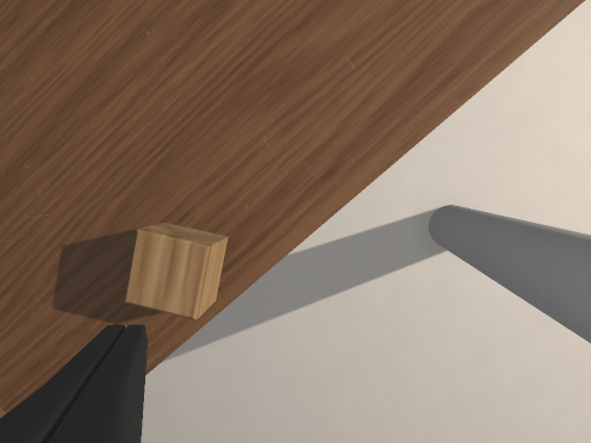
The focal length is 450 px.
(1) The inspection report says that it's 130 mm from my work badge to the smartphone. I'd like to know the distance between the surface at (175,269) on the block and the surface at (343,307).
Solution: It's about 849 mm.
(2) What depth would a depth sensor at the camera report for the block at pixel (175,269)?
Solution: I'd say 164 mm.
